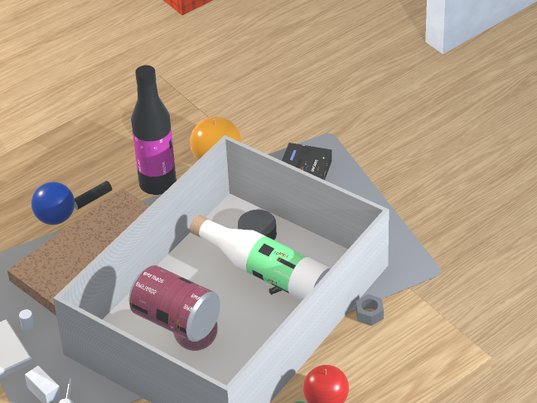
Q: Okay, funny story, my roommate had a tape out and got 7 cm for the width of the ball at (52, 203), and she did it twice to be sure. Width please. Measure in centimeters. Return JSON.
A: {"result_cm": 7}
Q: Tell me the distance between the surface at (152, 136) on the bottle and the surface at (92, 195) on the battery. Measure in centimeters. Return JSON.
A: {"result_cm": 16}
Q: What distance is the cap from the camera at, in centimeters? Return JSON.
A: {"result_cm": 251}
